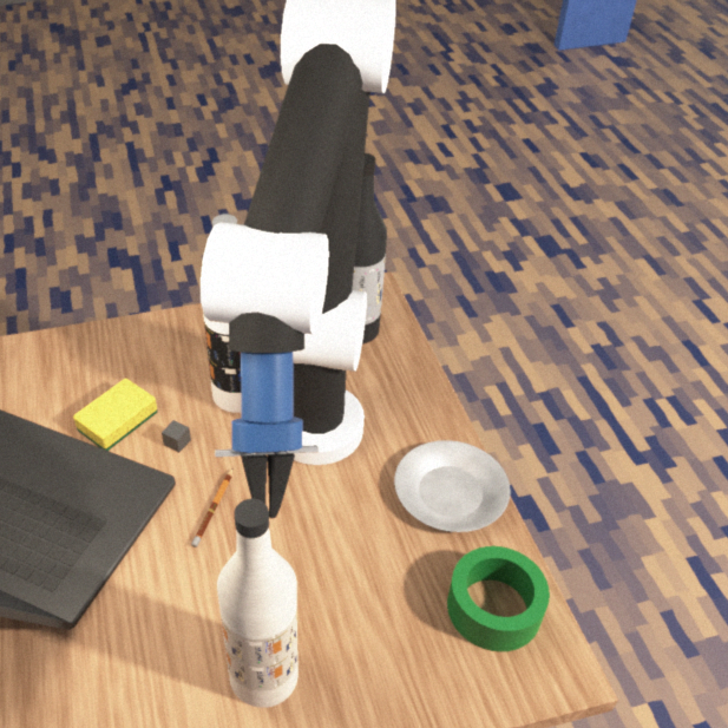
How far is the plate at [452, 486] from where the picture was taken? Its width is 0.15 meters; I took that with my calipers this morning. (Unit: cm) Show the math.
Actual size = 15.0 cm (your figure)
Endpoints: (395, 486), (509, 486)
Size in the image = 509 - 395 = 114 px
Focal length ≈ 860 px
Depth = focal length × actual size / size in the image = 860 × 15.0 / 114 = 113.2 cm
